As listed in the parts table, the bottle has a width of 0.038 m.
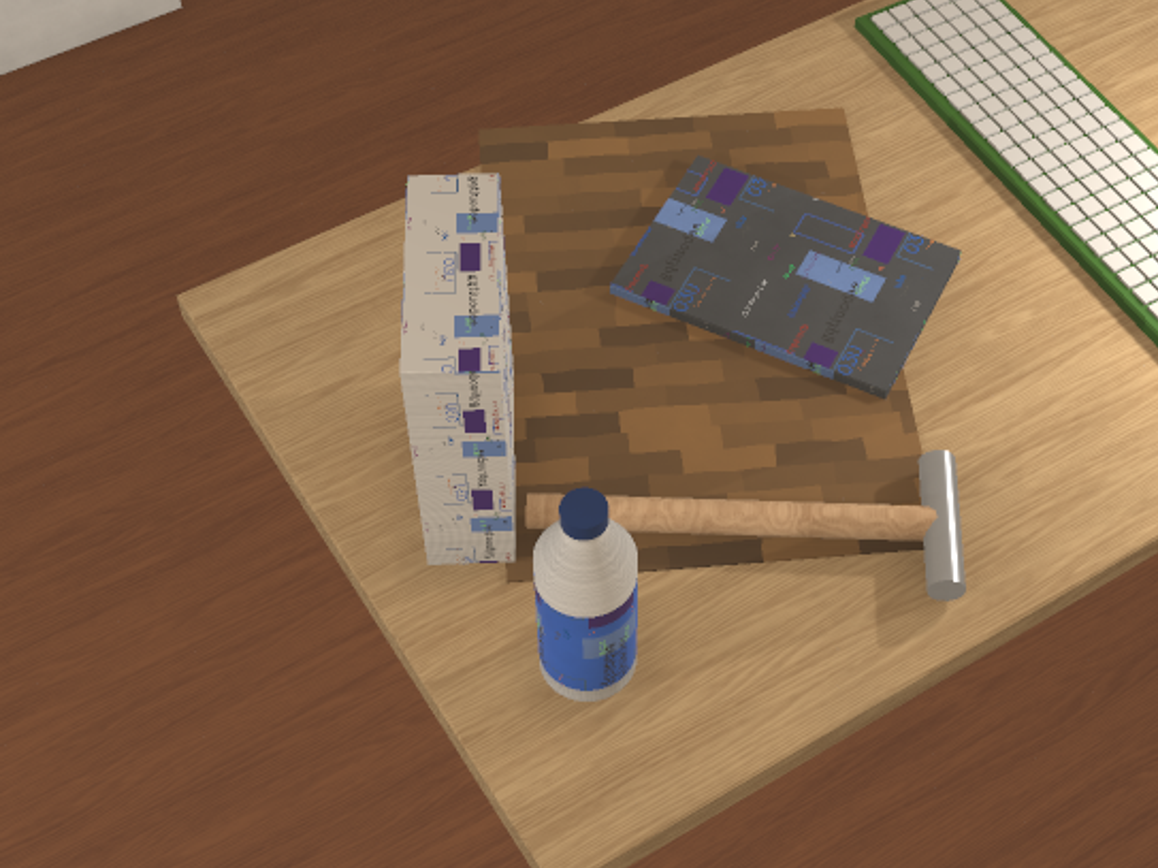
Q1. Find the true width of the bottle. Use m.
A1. 0.038 m

